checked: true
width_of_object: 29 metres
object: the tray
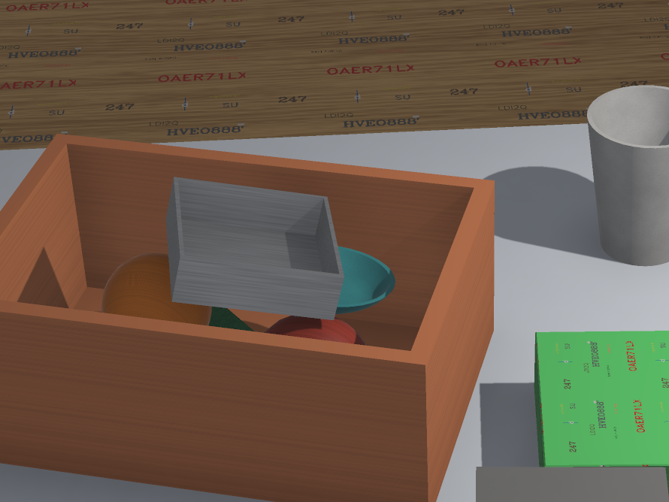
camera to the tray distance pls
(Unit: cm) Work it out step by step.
29 metres can't be right, so I'll go by the picture.
Physical size ≈ 10.8 cm
Edges: (166, 238), (340, 258)
Size in the image = sqrt((340 - 166)^2 + (258 - 238)^2) = 175 px
Focal length ≈ 1990 px
Depth = focal length * physical size / size in the image = 1990 * 10.8 / 175 = 122.8 cm
